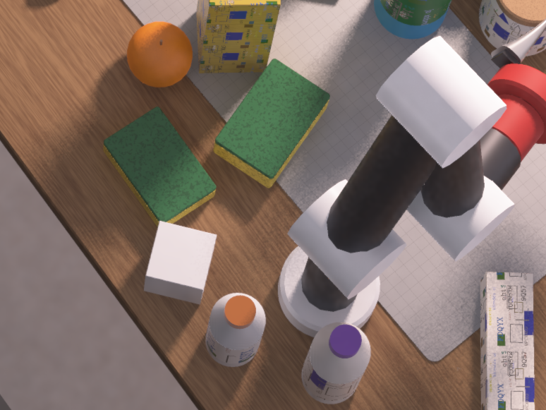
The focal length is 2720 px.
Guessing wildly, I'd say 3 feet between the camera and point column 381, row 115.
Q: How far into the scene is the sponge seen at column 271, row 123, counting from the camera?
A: Approx. 9 feet
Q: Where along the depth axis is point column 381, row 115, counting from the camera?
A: Approx. 9 feet
